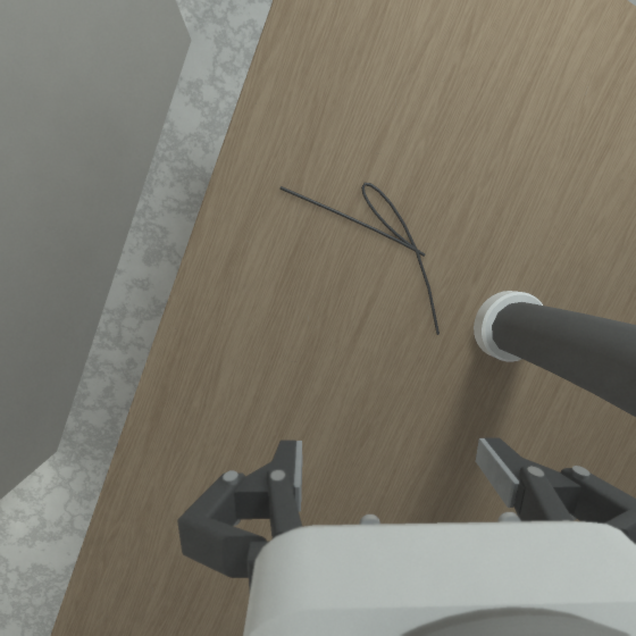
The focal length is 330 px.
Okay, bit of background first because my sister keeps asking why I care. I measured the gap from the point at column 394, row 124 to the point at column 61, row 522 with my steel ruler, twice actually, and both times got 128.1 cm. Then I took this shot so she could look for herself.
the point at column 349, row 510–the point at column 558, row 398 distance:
30.2 cm
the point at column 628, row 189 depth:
38.4 cm
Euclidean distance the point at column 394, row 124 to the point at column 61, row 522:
128.1 cm
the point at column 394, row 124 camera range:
34.3 cm
